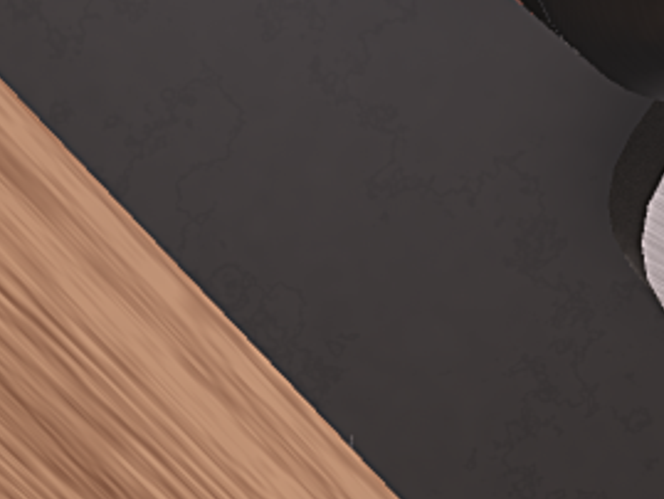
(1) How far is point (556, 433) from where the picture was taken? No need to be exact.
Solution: Close to 39 cm.
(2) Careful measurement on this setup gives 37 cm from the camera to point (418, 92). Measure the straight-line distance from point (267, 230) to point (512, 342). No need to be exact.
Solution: It comes to 8 cm.
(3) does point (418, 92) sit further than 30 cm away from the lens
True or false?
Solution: true
